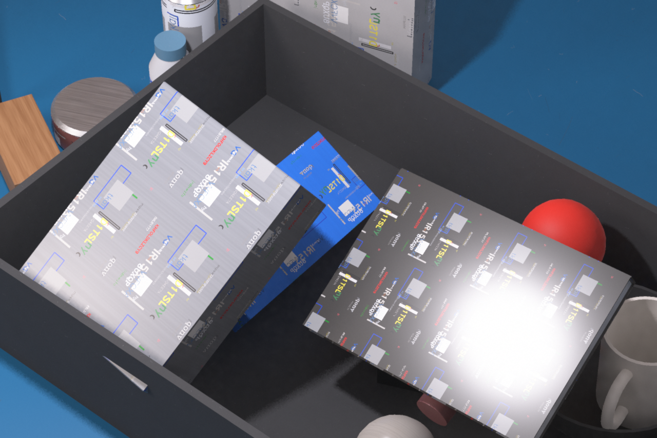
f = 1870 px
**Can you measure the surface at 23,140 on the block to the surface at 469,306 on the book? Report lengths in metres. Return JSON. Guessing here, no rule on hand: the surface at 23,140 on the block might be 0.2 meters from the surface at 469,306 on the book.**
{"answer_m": 0.5}

